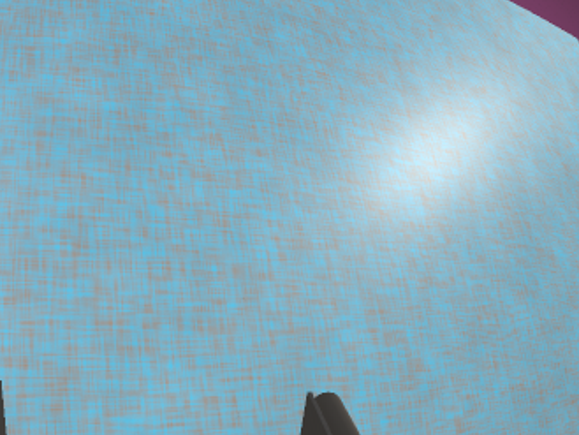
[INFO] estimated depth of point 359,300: 0.416 meters.
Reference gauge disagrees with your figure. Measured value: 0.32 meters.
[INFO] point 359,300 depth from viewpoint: 0.32 meters.
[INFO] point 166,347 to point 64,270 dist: 0.059 meters.
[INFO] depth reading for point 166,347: 0.252 meters.
